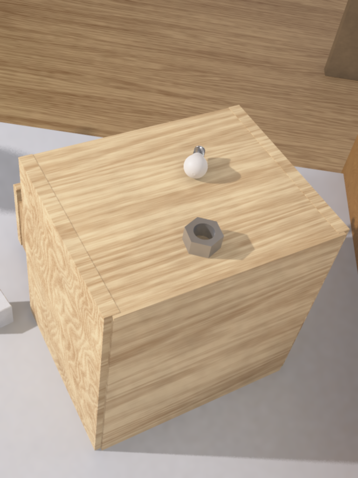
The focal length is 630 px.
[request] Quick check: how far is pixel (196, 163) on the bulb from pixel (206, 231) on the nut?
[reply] Just about 7.8 centimetres.
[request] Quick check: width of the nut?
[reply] Probably around 3.6 centimetres.
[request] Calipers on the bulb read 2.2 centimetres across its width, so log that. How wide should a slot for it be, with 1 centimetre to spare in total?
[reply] It works out to 3.2 centimetres.
